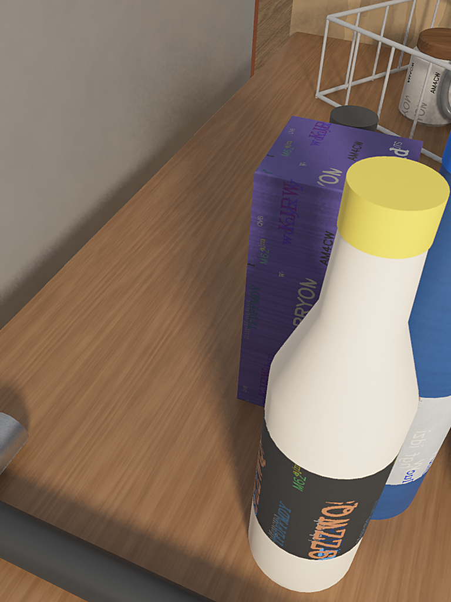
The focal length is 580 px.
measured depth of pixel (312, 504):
24.5cm
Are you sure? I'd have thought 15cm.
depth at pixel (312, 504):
24.5cm
